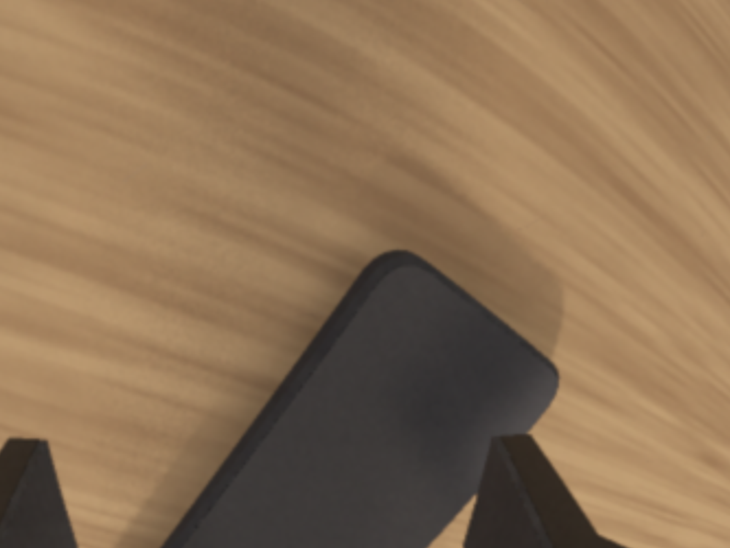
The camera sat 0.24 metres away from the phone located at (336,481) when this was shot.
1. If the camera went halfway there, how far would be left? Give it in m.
0.12 metres.
